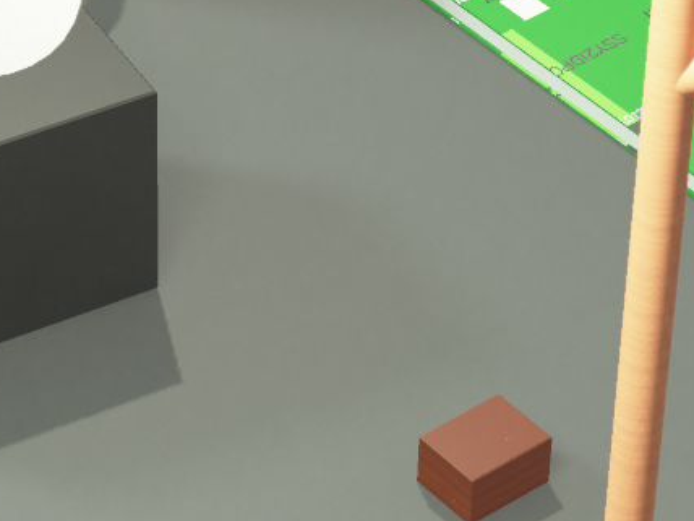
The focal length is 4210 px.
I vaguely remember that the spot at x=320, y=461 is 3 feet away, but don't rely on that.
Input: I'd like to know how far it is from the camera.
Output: 4.2 feet
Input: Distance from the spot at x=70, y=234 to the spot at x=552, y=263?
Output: 0.5 feet
